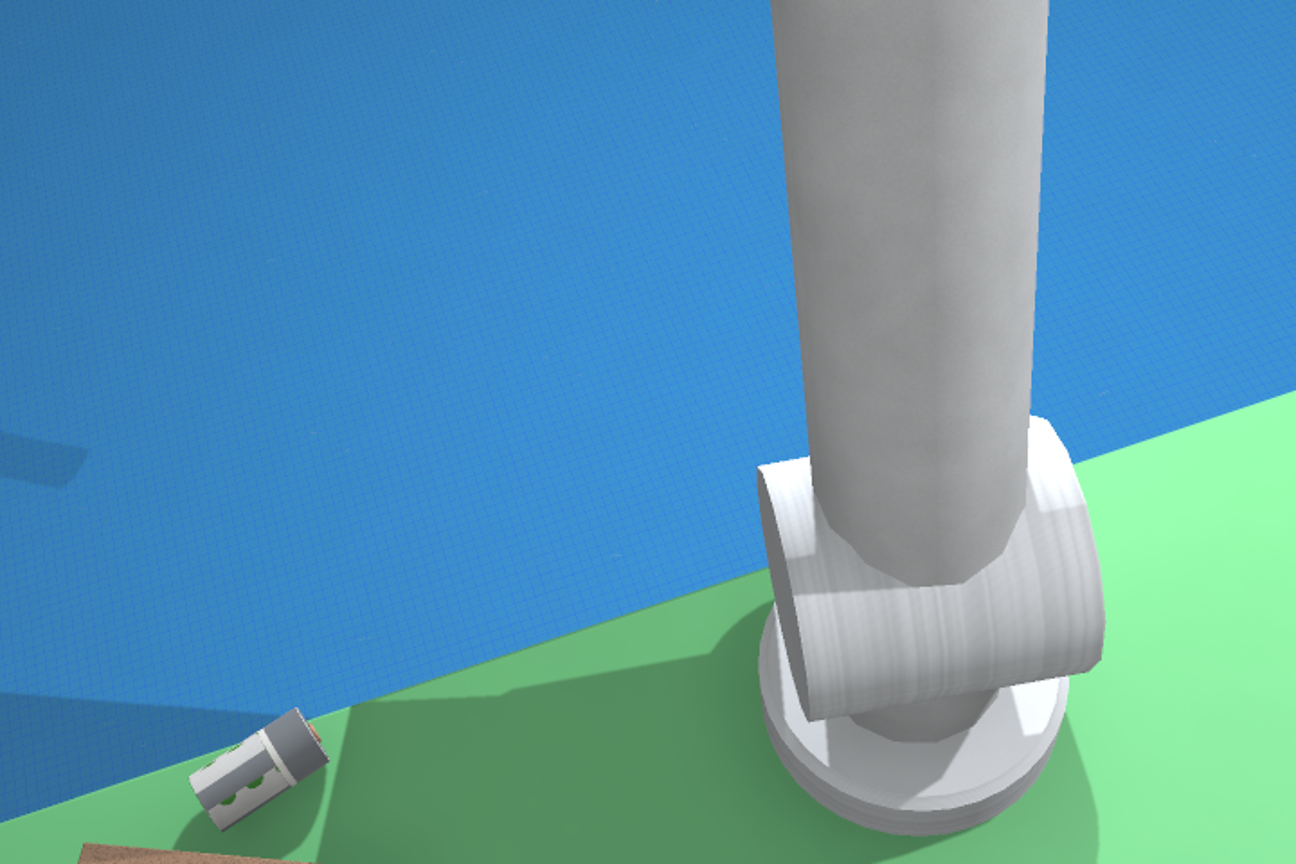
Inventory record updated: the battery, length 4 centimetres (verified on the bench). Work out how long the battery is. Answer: 4 centimetres
